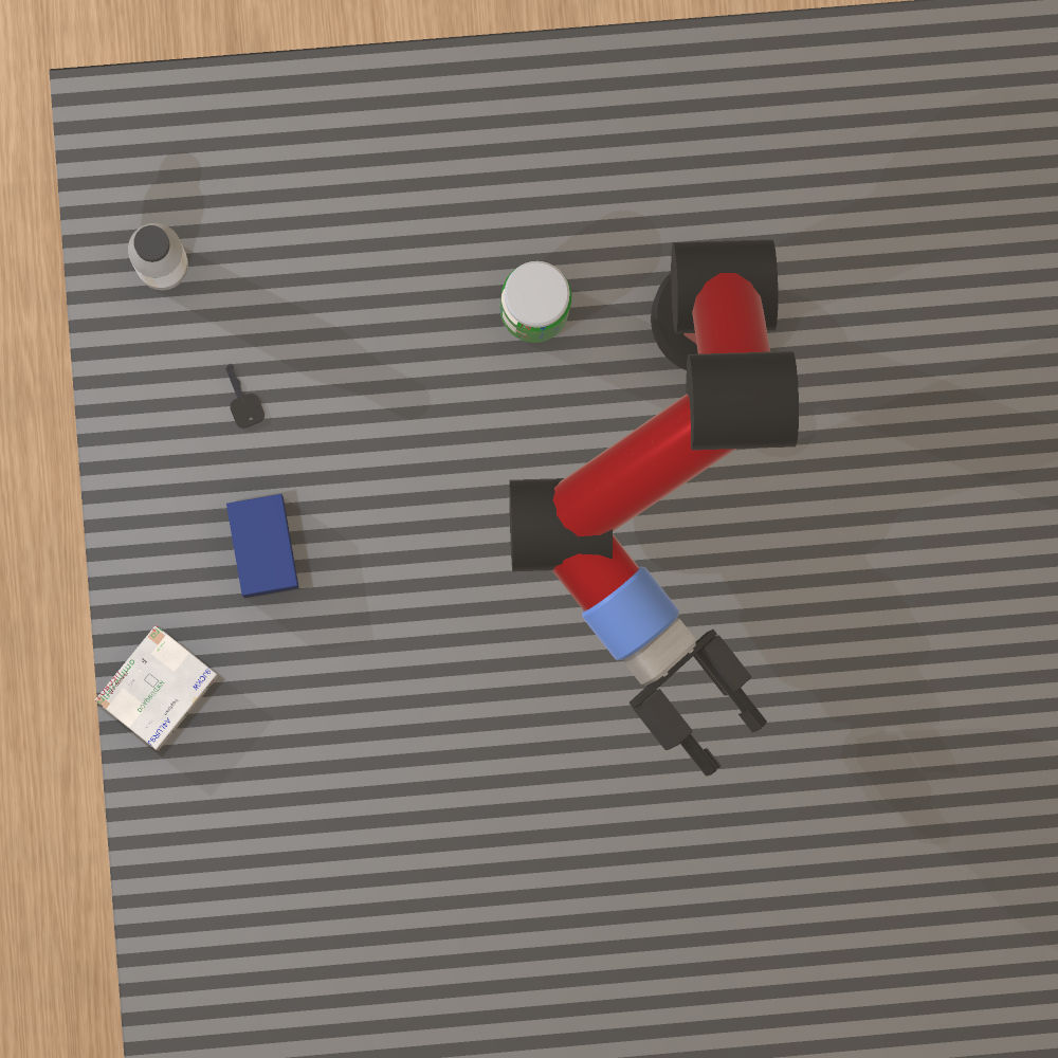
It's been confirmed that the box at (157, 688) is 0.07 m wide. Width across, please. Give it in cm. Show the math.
True size = 7.0 cm (given)
So the width is 7.0 cm.
